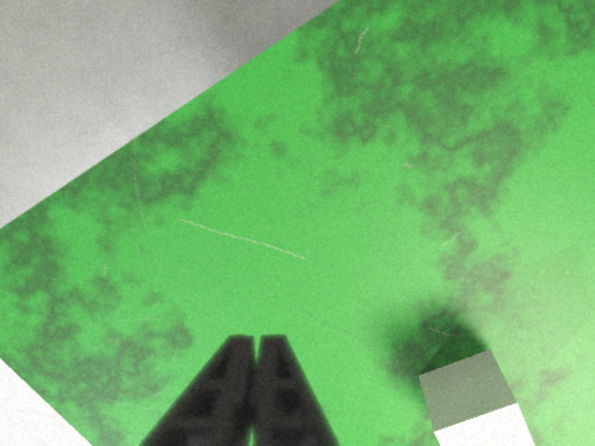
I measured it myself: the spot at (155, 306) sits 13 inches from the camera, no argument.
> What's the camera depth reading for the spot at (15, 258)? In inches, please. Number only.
12.6
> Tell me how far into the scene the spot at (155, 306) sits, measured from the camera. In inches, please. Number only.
13
